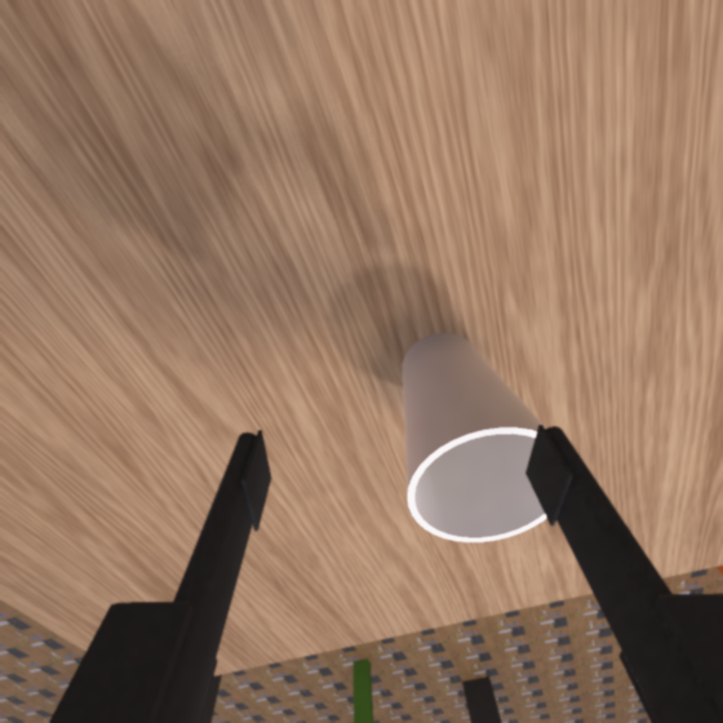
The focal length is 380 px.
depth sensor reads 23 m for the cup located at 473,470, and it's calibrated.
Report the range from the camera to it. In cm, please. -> I think there's been a mix-up: it looks like 23 cm, not 23 m.
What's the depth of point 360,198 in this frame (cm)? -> 22 cm
